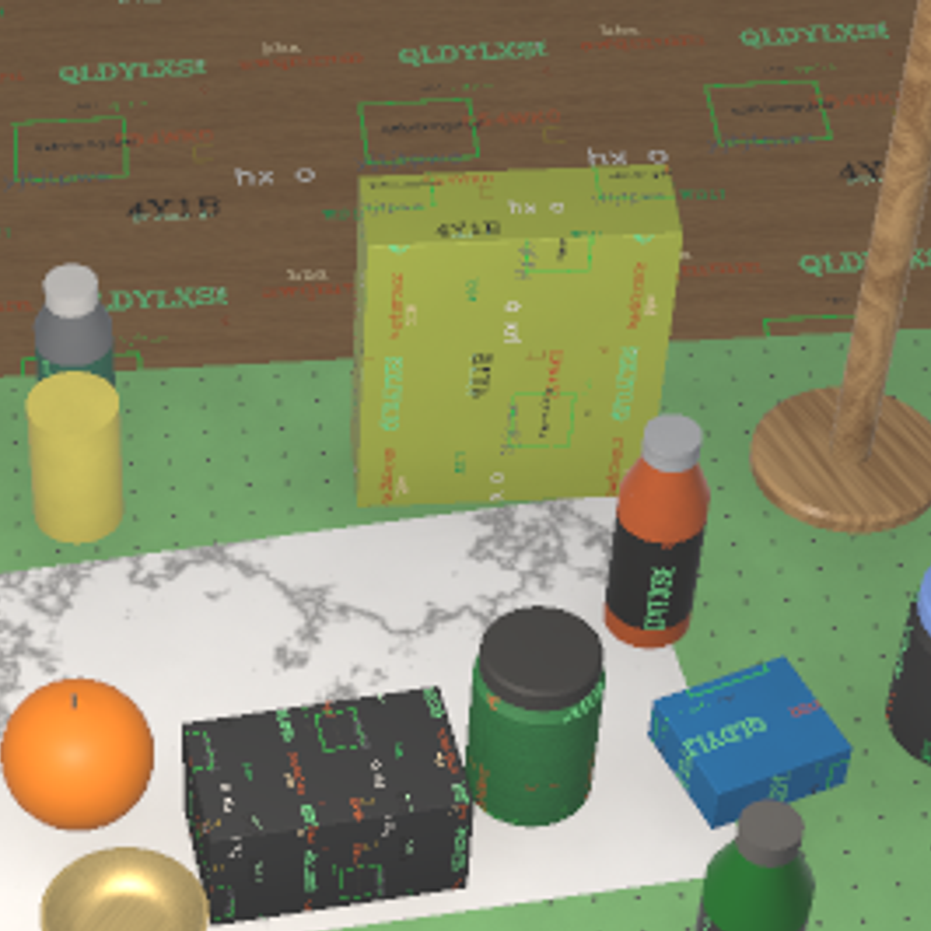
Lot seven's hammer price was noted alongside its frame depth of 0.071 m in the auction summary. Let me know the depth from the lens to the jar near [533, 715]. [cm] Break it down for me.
True size ≈ 11.7 cm
Edges: (522, 825), (547, 606)
Apparent size = √((547 - 522)² + (825 - 606)²) = 220 px
Focal length ≈ 3170 px
Depth = focal length · true size / apparent size = 3170 · 11.7 / 220 = 168.6 cm
